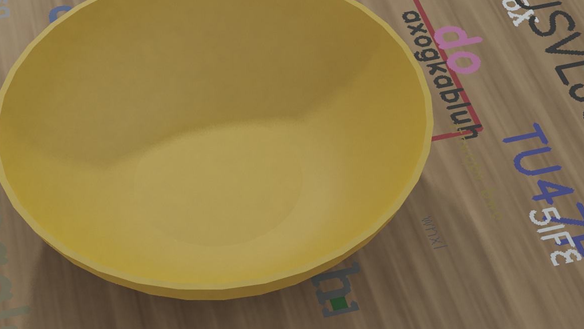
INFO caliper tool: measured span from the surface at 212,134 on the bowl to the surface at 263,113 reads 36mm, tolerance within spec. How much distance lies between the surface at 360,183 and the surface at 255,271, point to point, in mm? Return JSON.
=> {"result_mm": 86}
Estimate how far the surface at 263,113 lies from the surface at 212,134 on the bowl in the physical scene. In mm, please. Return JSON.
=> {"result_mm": 36}
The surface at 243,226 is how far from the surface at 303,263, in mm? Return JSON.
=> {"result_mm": 56}
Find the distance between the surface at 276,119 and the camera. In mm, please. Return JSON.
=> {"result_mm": 773}
